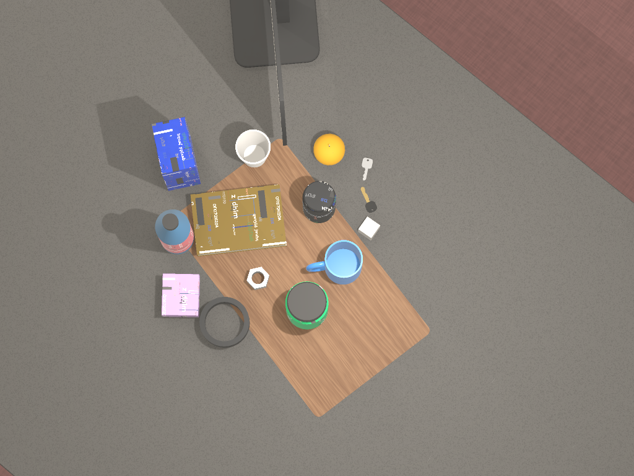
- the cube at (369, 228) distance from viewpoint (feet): 12
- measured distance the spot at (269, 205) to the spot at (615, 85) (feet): 4.2
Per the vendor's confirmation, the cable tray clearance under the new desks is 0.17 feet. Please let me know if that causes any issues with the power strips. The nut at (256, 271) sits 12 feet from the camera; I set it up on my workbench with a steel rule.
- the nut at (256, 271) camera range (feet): 12
